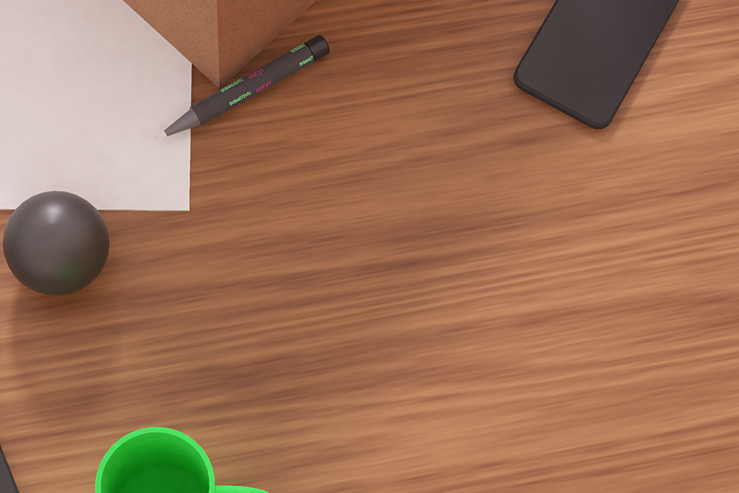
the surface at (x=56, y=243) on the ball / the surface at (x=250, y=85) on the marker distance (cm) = 18.1
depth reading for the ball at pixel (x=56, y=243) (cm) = 108.8
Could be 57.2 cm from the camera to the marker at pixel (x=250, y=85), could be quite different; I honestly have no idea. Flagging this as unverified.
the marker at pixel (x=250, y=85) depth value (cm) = 118.2
